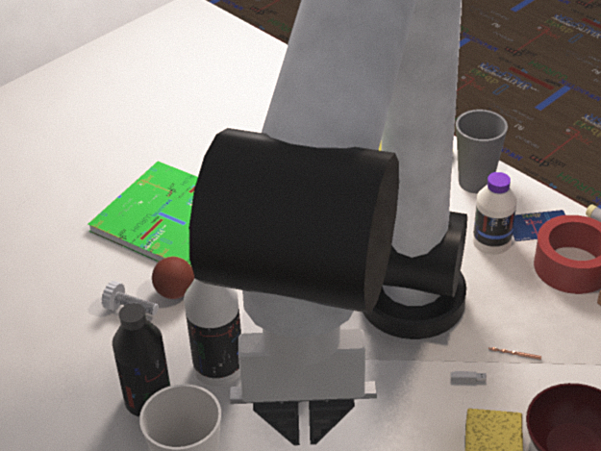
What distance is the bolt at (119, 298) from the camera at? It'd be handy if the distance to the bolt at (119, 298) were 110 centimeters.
146 centimeters
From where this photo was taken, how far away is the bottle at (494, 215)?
148.8 centimeters
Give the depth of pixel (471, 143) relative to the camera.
156.2 centimeters
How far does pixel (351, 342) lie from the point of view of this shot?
80.8 centimeters
